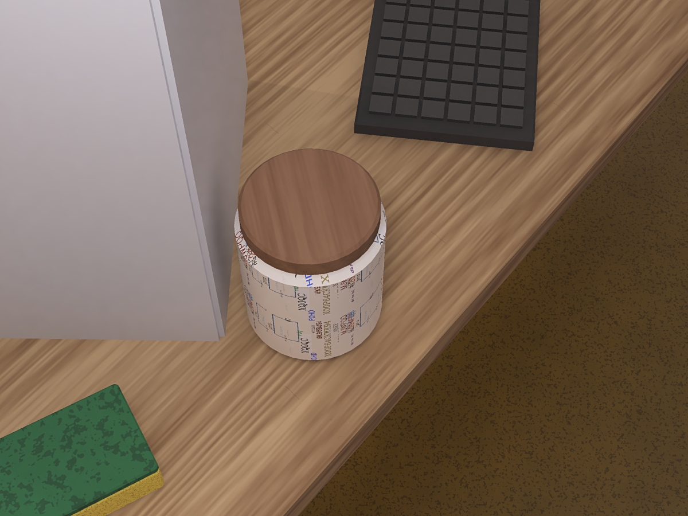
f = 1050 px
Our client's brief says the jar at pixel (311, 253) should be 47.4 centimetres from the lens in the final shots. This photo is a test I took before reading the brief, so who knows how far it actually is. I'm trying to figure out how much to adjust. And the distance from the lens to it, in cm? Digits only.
57.6
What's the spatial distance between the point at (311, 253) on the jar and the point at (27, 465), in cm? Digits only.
20.4
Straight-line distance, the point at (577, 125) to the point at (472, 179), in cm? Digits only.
9.5
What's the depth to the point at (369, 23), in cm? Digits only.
83.2
